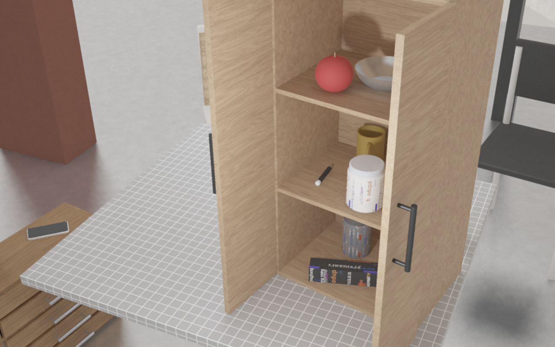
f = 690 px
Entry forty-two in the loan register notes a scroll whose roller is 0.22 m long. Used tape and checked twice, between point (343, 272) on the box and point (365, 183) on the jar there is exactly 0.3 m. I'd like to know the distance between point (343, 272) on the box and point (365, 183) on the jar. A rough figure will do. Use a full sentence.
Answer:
Measured point to point, point (343, 272) on the box and point (365, 183) on the jar are 0.3 m apart.
